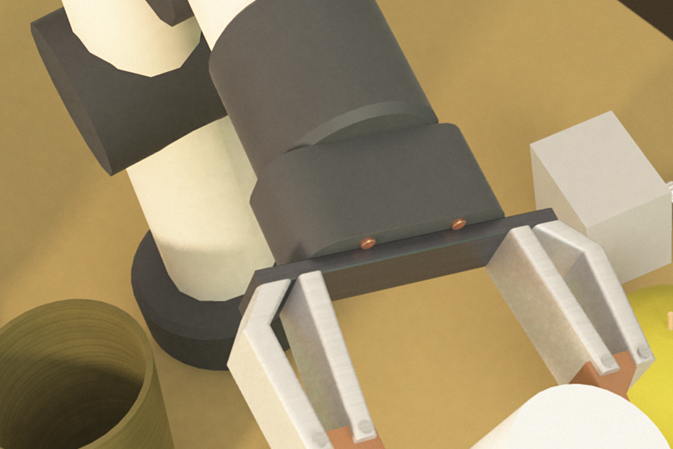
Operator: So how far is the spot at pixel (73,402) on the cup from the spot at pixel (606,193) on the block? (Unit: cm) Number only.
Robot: 27
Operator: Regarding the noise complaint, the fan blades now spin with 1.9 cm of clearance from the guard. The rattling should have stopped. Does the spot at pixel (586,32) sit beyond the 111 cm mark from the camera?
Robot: No.
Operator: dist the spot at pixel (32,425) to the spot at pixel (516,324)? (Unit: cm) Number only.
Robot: 23.8
